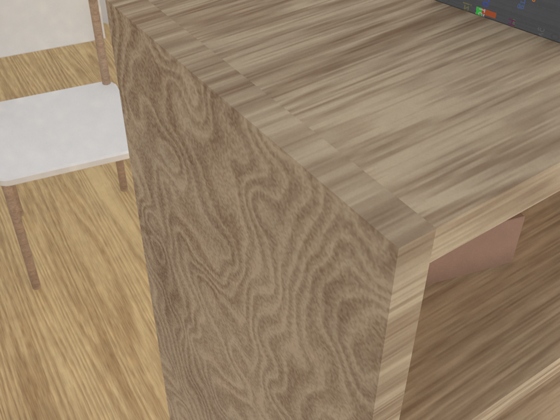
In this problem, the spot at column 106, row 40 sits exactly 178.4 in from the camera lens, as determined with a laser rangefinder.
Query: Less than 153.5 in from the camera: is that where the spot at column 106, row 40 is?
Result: no
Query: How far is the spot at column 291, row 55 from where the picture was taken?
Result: 14.4 in
